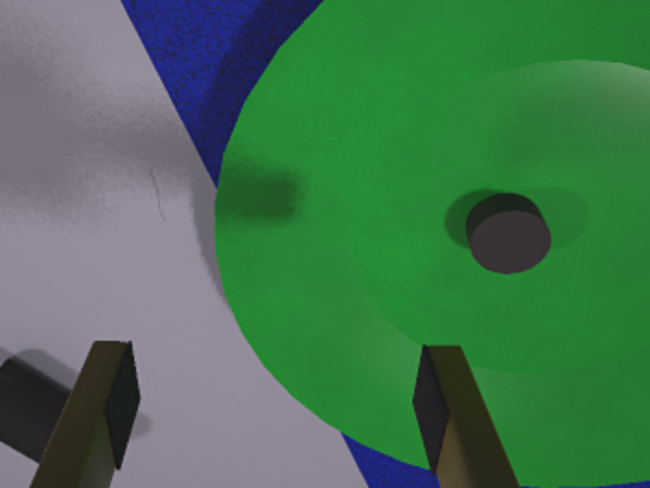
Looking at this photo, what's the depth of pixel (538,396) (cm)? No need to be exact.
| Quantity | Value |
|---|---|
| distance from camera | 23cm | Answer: The depth of pixel (538,396) is 23cm.
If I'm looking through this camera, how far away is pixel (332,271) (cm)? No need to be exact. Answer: Relative to the camera, pixel (332,271) sits at a depth of 20cm.
